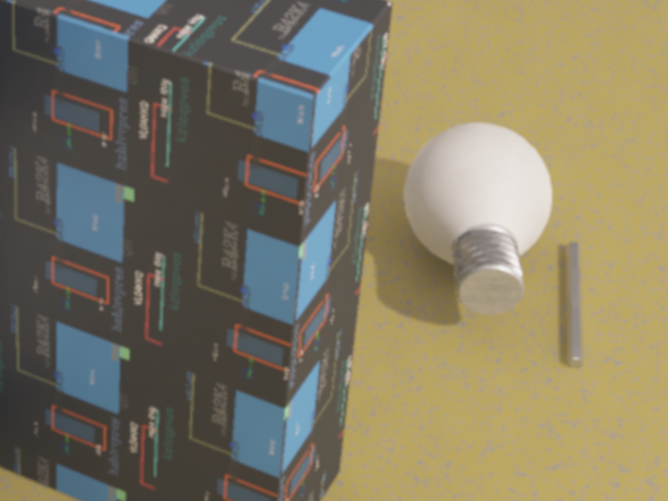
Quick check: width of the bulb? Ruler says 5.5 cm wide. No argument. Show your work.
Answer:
True span: about 5.5 cm (given)
Answer: 5.5 cm
